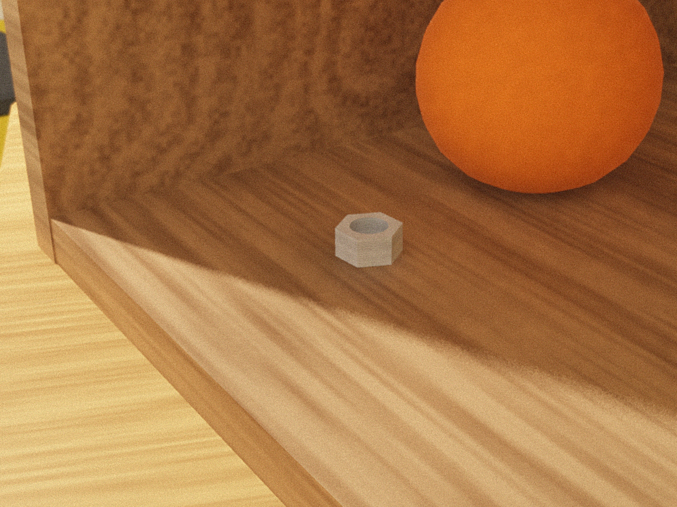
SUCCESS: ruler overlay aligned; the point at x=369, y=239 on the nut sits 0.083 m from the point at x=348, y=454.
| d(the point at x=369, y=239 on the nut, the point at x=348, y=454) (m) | 0.083 |
